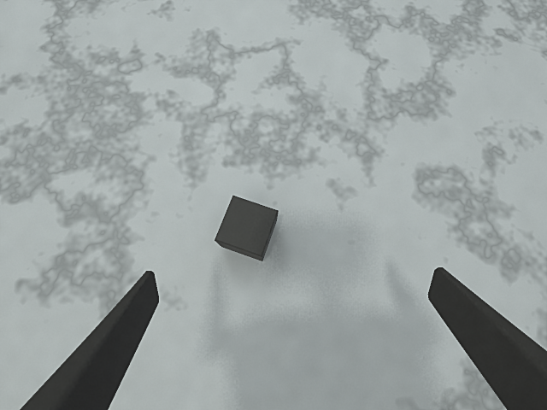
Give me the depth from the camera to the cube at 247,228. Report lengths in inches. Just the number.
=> 6.5
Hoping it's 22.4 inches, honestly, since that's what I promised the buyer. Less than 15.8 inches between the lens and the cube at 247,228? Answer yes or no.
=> Yes
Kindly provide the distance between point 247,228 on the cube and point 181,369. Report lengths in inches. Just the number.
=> 3.7
